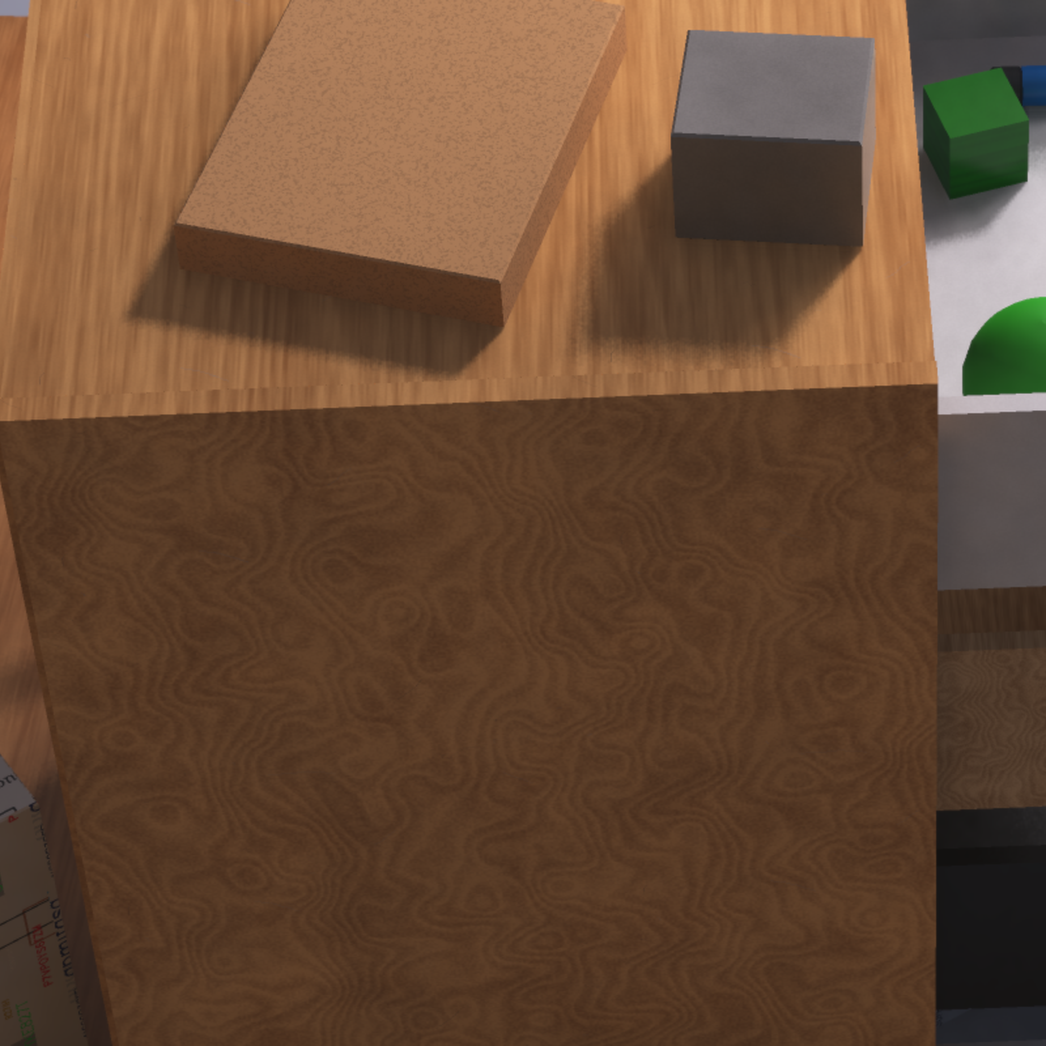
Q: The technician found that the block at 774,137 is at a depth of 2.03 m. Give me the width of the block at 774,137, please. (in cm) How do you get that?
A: Distance from the camera ≈ 203.0 cm (from the question)
Edge pixels: (671, 132), (873, 142)
Size in the image = √((873 - 671)² + (142 - 132)²) = 202 px
Focal length ≈ 4880 px
Physical size = distance from the camera · size in the image / focal length = 203.0 · 202 / 4880 = 8.4 cm
